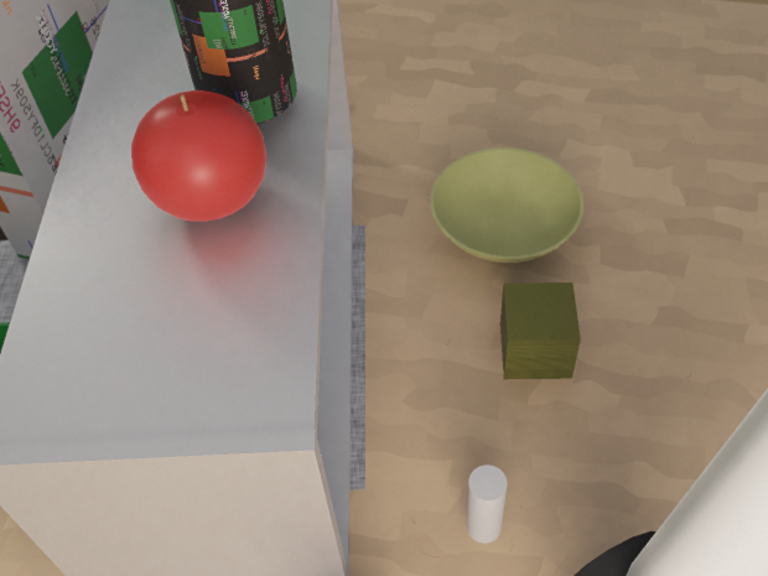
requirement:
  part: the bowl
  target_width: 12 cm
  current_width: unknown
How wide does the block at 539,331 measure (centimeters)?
6.2
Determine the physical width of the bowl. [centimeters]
14
